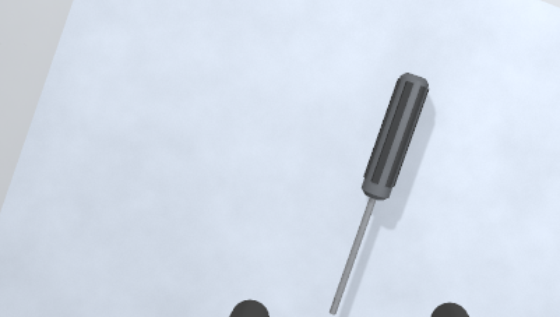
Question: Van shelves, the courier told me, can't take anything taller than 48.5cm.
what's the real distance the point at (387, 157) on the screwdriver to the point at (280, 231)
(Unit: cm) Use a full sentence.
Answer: Between the point at (387, 157) on the screwdriver and the point at (280, 231), the distance is 8.7 cm.

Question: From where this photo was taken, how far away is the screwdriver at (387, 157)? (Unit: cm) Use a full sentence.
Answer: Measured from the camera, the screwdriver at (387, 157) is 32.4 cm away.

